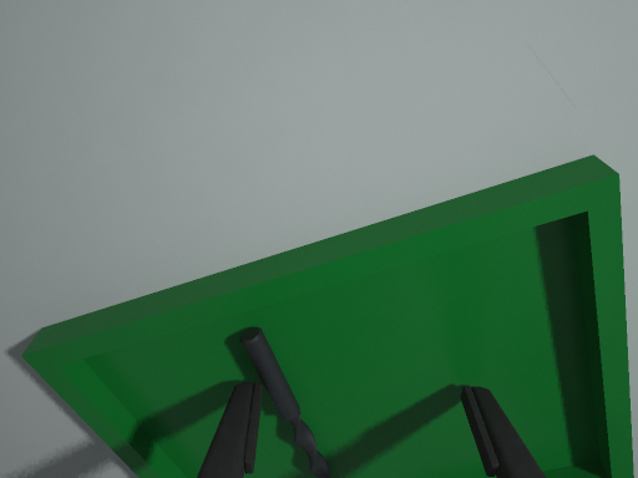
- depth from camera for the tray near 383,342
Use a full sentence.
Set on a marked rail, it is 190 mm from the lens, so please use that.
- The tray near 383,342 has a depth from the camera of 190 mm.
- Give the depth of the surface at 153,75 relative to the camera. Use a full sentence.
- The z-distance from the camera to the surface at 153,75 is 140 mm.
